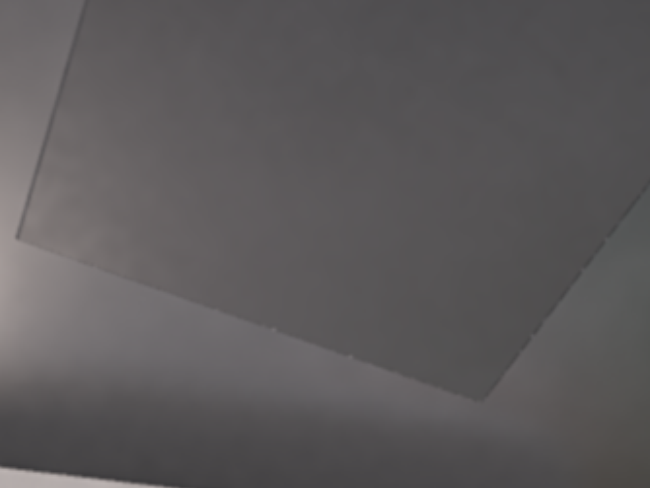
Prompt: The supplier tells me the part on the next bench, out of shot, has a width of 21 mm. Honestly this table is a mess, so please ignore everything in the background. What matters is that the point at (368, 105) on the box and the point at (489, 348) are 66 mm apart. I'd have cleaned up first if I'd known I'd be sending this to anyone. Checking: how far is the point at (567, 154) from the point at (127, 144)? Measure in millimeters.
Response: about 85 mm

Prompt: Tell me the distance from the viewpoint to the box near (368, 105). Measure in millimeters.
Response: about 159 mm

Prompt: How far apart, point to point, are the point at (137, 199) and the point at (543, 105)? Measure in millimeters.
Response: about 82 mm

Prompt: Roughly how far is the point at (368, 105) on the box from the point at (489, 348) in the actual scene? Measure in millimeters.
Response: 66 mm

